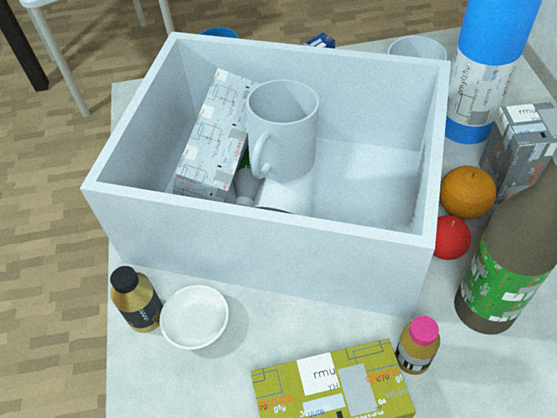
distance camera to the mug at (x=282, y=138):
0.62m
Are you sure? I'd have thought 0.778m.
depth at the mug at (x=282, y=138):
0.62m
